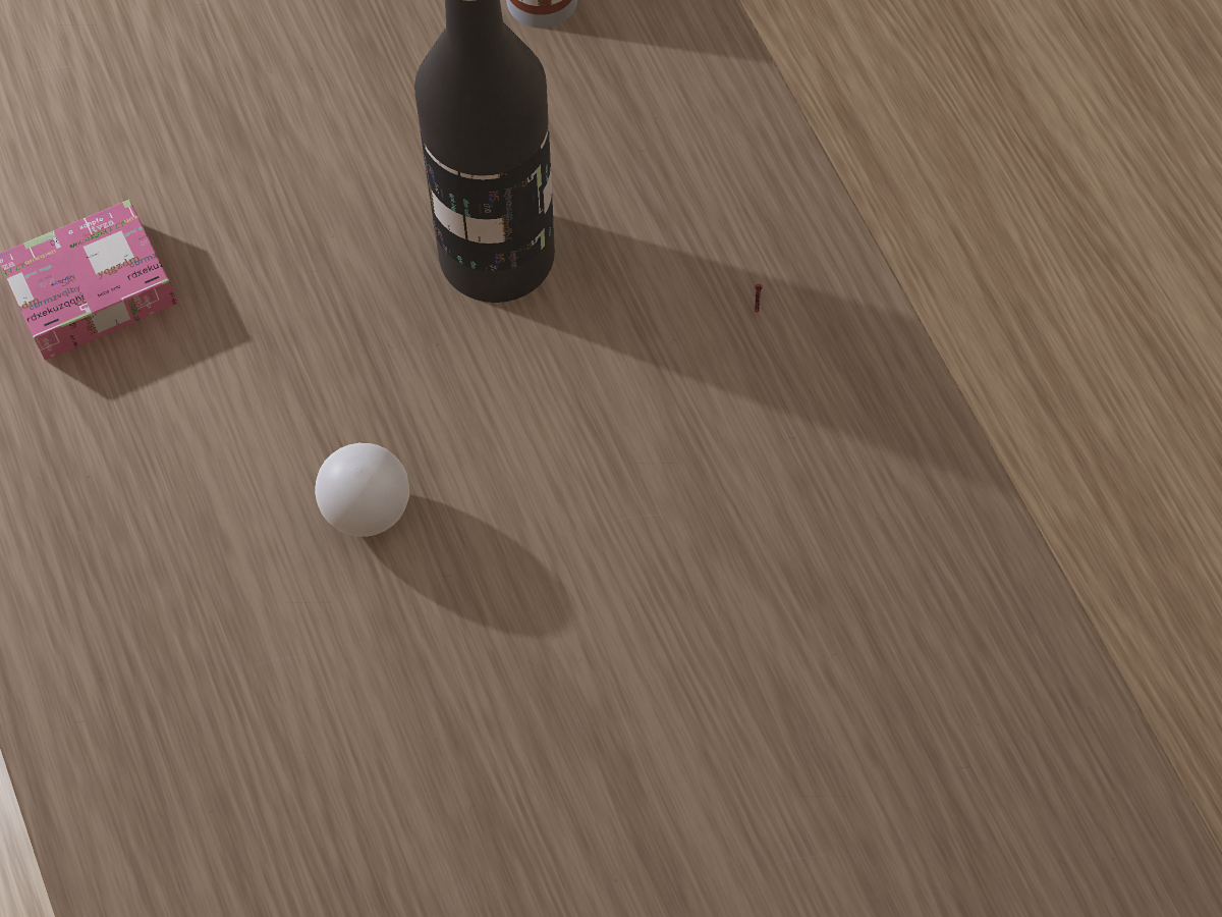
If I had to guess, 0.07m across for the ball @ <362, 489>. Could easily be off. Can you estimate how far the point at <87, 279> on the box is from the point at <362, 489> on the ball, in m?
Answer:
About 0.24m, straight-line.
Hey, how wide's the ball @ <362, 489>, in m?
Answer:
0.06m wide.
